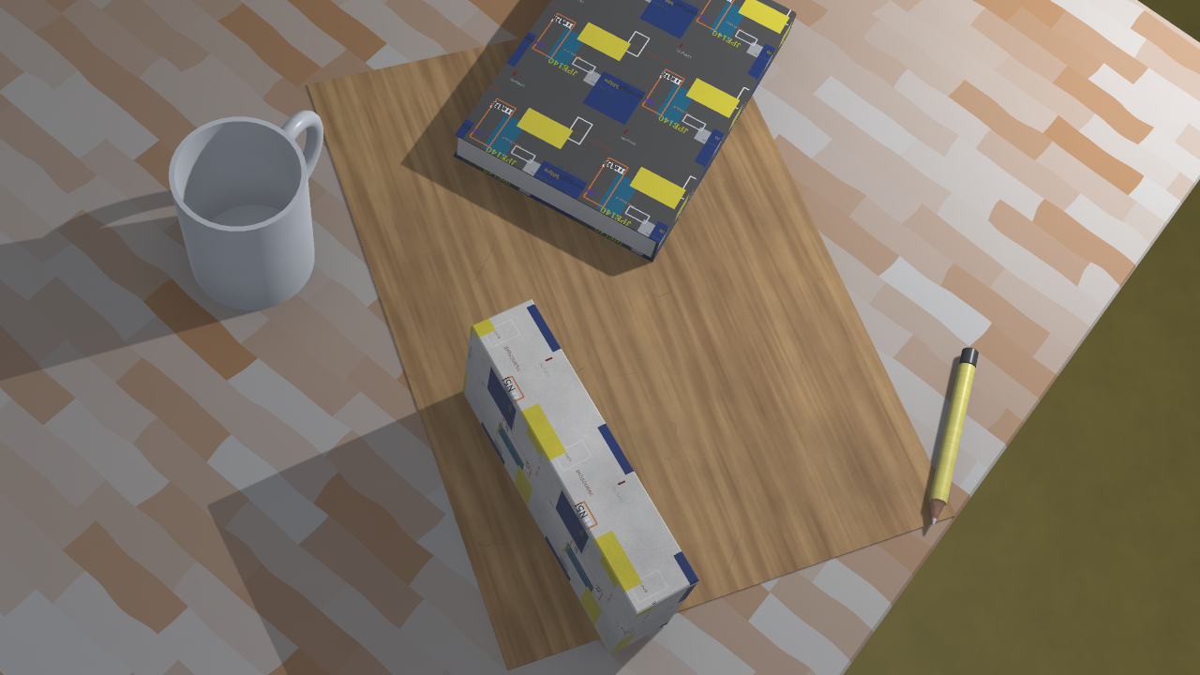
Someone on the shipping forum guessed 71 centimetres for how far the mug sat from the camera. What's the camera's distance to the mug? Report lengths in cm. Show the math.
Real span ≈ 11.4 cm
Edges: (246, 117), (246, 309)
Span in pixels = 309 − 117 = 192 px
Focal length ≈ 1390 px
Distance = focal length × real span ÷ span in pixels = 1390 × 11.4 ÷ 192 = 82.5 cm
